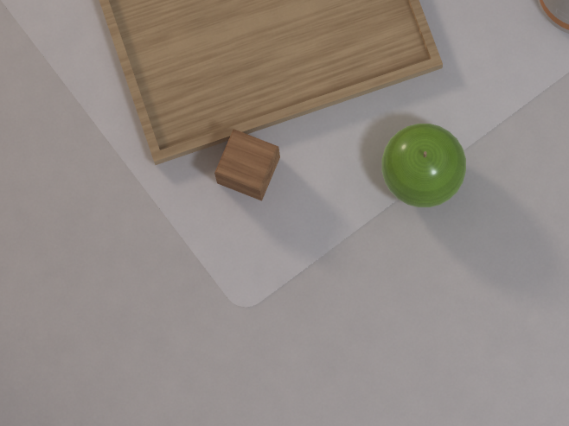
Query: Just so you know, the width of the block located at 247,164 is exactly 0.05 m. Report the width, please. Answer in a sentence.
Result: Width-wise, the block located at 247,164 comes in at 0.05 m.
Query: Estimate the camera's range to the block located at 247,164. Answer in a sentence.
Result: The distance between the lens and the block located at 247,164 is 2.19 m.
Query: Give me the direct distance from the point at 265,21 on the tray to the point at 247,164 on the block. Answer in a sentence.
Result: Taking depth into account, the point at 265,21 on the tray and the point at 247,164 on the block are 0.16 m apart.
